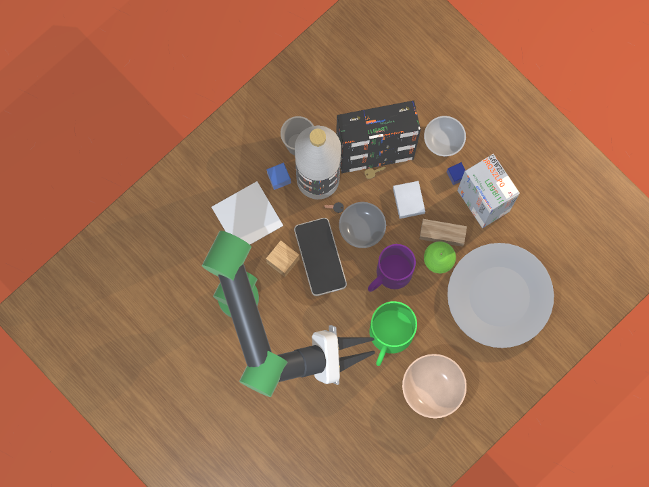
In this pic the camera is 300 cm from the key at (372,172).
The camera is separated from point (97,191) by 369 cm.
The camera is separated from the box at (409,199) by 297 cm.
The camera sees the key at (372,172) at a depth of 300 cm.
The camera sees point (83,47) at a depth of 377 cm.
